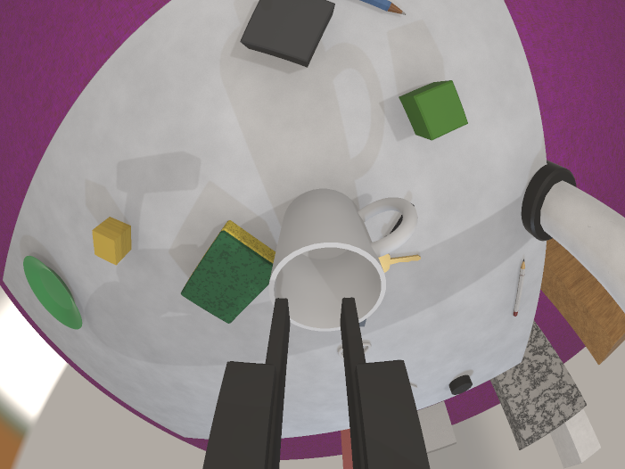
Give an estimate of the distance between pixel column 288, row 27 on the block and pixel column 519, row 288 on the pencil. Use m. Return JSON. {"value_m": 0.387}
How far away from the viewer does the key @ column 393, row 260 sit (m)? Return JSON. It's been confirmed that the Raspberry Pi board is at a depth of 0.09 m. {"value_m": 0.239}
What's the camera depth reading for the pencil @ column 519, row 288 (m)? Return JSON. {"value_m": 0.263}
